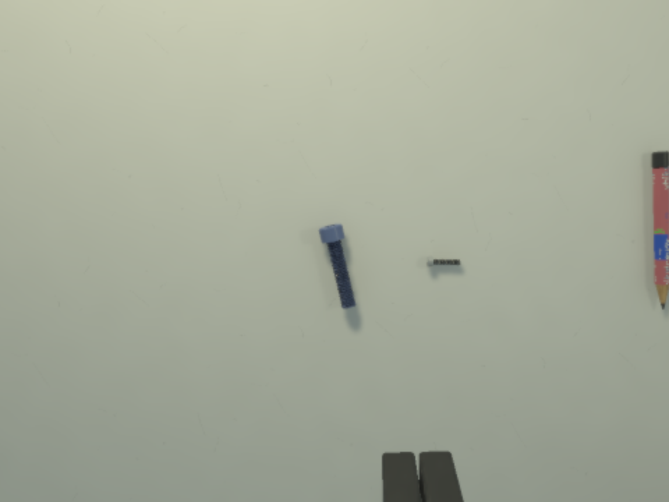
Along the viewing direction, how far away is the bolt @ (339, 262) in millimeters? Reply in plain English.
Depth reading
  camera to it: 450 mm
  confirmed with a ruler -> Depth: 450 mm.
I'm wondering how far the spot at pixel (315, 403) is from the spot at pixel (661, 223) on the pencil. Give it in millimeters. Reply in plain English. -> I get 304 mm.
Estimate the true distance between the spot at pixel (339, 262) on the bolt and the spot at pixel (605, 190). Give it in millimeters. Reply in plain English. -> 212 mm
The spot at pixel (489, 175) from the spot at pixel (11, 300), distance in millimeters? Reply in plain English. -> It comes to 392 mm.
